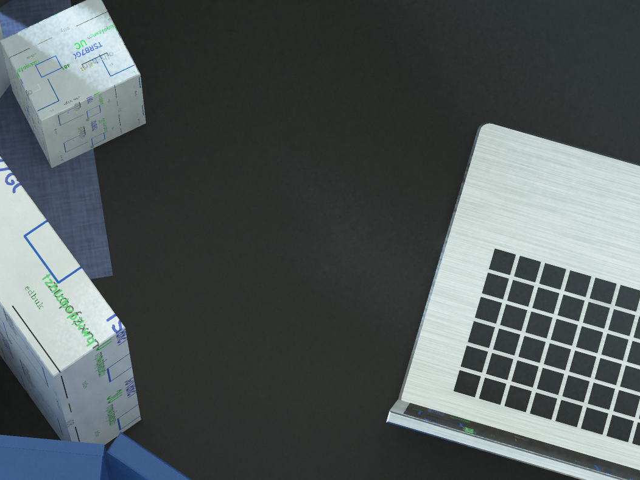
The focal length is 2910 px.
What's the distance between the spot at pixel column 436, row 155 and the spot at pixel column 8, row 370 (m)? 0.35 m
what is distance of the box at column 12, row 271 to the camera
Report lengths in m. 1.84 m
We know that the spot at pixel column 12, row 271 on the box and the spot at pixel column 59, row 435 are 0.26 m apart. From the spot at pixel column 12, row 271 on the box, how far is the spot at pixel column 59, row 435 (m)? 0.26 m
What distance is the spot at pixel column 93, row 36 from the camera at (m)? 2.03 m
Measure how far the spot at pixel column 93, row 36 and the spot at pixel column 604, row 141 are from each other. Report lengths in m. 0.39 m
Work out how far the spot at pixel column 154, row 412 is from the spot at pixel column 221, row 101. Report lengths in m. 0.24 m
